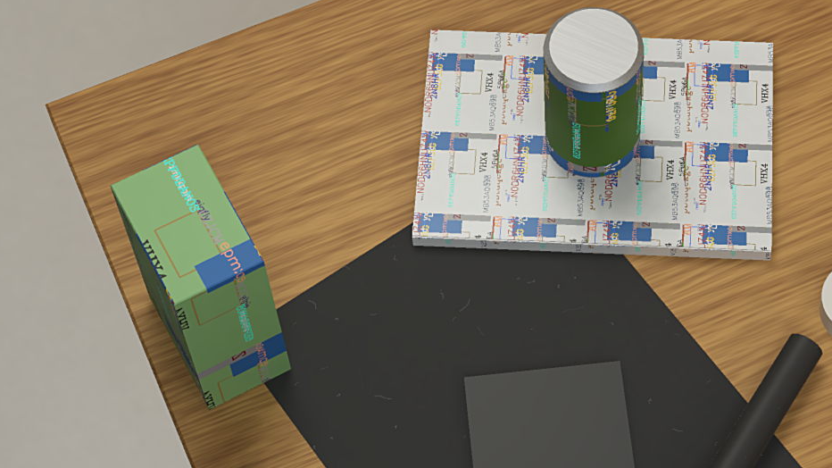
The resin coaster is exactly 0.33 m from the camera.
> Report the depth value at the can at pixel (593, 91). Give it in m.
Roughly 1.54 m.
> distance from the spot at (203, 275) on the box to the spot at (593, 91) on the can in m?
Roughly 0.28 m.
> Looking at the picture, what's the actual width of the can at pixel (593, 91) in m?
Roughly 0.06 m.
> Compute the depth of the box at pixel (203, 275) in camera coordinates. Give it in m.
Roughly 1.45 m.
